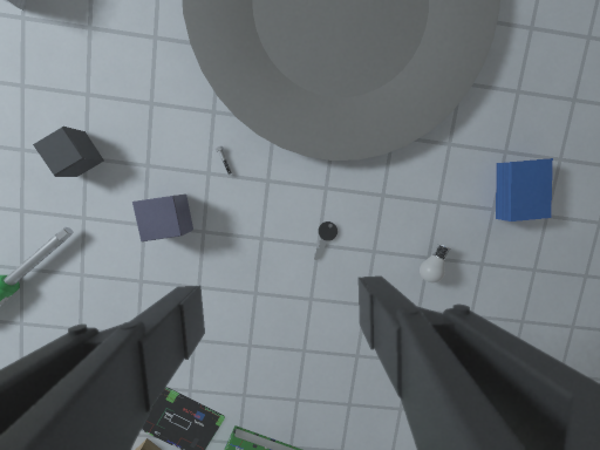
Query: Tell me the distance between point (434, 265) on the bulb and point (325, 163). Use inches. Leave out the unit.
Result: 5.3
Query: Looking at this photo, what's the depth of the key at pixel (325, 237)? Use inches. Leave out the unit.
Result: 11.3
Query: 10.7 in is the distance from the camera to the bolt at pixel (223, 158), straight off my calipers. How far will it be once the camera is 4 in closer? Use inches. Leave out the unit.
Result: 6.7
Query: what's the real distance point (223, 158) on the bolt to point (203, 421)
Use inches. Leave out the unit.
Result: 10.2
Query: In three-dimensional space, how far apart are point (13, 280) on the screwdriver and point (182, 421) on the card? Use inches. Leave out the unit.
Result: 8
